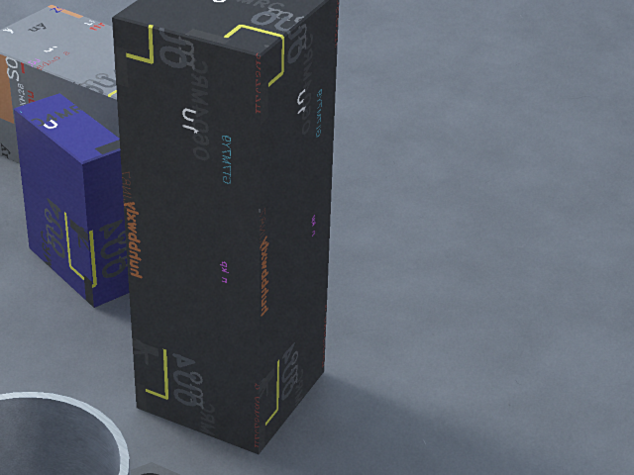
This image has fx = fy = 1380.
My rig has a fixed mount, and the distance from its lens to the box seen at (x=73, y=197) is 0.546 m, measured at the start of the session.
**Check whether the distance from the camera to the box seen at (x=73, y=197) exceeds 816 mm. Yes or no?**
No.

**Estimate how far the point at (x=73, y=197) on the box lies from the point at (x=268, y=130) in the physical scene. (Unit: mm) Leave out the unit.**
144

